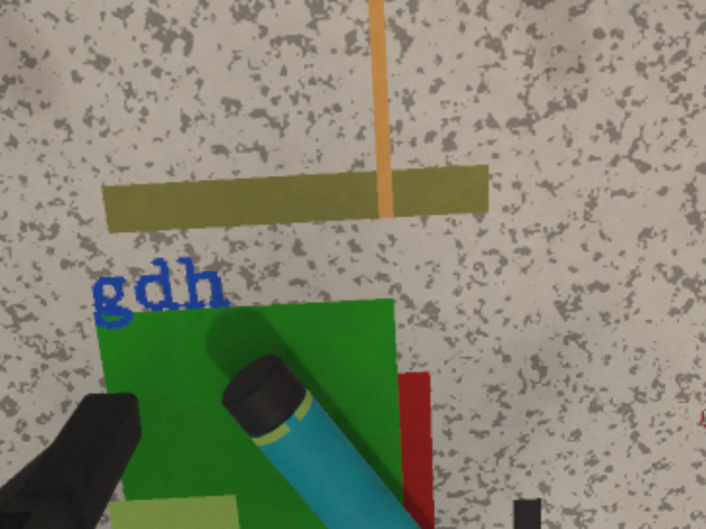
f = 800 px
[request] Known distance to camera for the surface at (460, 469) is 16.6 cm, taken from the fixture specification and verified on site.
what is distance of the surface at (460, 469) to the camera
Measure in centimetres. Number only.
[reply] 16.6
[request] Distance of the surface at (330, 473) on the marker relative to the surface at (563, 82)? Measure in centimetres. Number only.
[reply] 8.3
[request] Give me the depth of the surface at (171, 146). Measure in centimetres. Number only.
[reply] 14.2
